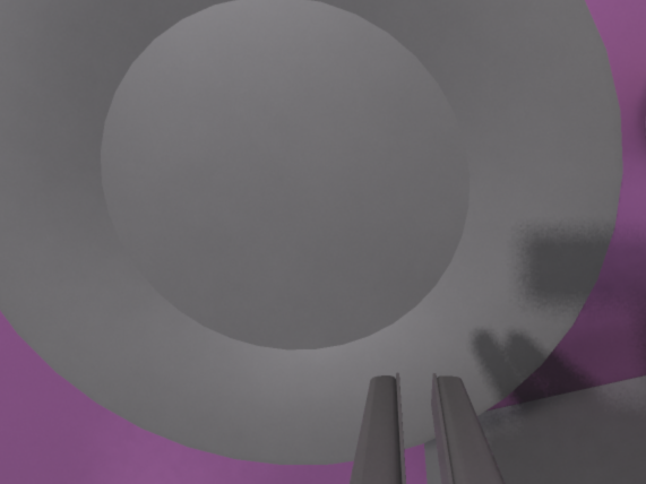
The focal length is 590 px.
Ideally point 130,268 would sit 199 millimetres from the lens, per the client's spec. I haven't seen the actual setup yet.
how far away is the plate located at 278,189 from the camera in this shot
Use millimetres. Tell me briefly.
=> The camera sees the plate located at 278,189 at a depth of 228 millimetres.
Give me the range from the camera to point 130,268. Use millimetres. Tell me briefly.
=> Measured from the camera, point 130,268 is 248 millimetres away.
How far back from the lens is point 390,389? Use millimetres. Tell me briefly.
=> The camera sees point 390,389 at a depth of 126 millimetres.
